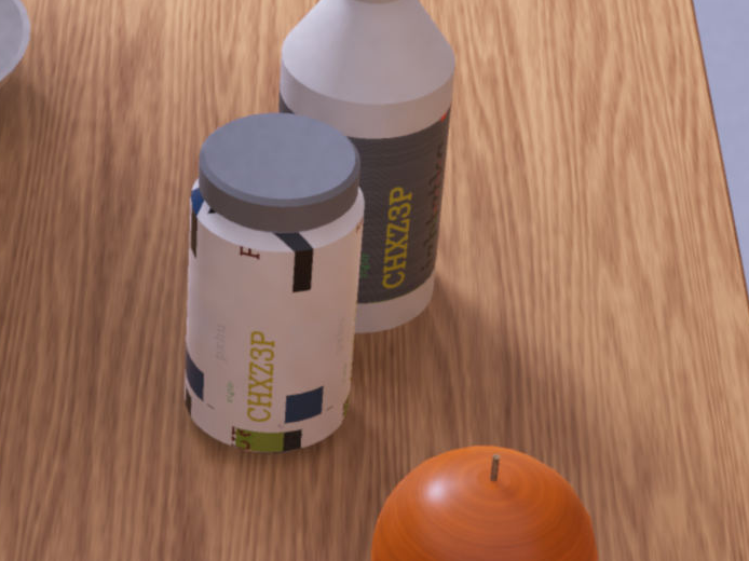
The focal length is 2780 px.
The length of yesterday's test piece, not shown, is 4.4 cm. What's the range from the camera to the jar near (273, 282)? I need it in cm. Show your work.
True size ≈ 12.8 cm
Opposite edges: (258, 452), (284, 113)
Size in the image = √((284 − 258)² + (452 − 113)²) = 340 px
Distance = focal length × true size ÷ size in the image = 2780 × 12.8 ÷ 340 = 104.7 cm
